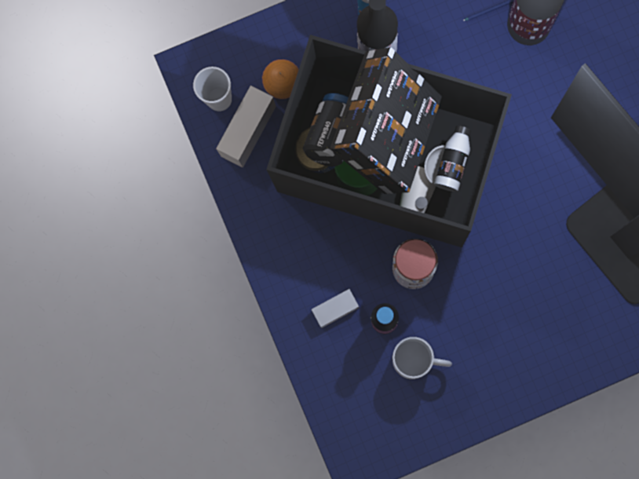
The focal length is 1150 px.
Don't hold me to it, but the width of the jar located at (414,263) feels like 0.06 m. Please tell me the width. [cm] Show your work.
Distance from the camera ≈ 211.1 cm
Endpoints: (392, 263), (436, 263)
Size in pixels = 436 − 392 = 44 px
Physical size = distance from the camera × size in pixels ÷ focal length = 211.1 × 44 ÷ 1150 = 8.1 cm
